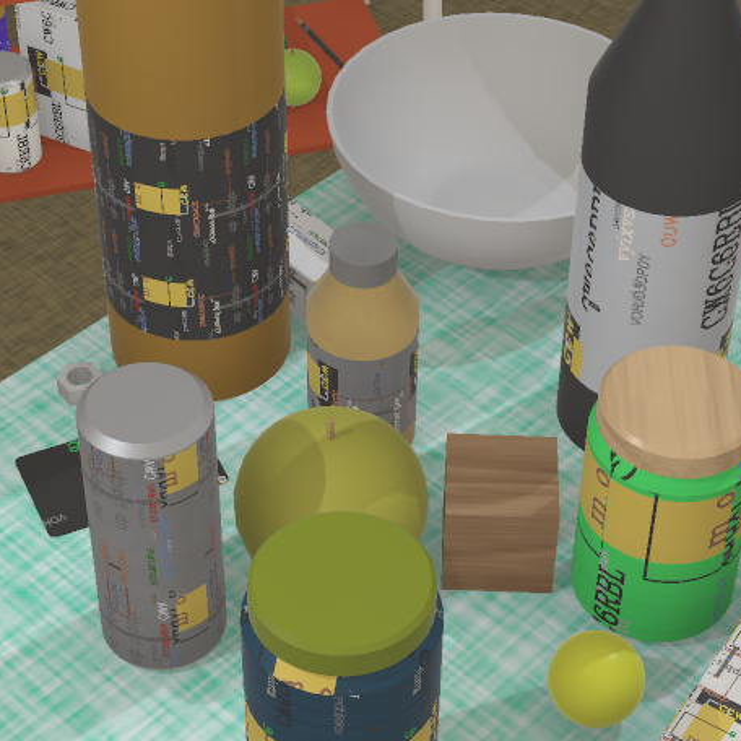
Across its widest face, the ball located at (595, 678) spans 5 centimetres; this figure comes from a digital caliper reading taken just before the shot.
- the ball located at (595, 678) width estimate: 5 centimetres
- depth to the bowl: 146 centimetres
